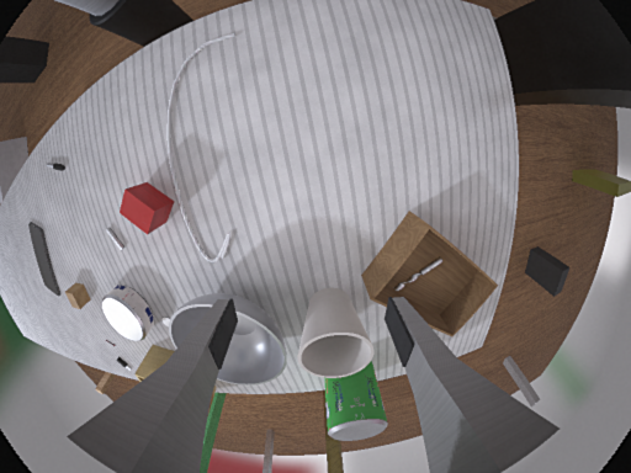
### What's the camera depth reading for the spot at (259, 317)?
7.9 inches

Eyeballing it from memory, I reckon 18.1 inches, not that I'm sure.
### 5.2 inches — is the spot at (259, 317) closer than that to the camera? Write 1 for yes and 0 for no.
0

